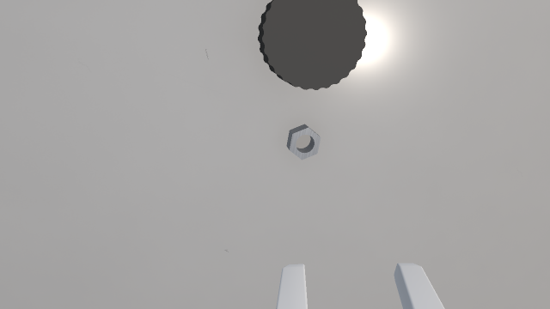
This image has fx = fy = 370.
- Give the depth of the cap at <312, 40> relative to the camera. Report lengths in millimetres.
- 172 millimetres
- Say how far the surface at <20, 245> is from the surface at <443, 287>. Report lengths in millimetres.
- 266 millimetres
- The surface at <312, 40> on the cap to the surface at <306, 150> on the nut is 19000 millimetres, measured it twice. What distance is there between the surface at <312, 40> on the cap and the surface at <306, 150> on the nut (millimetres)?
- 19000 millimetres can't be right. It looks like about 60 millimetres.
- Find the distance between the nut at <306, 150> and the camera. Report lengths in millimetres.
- 202 millimetres
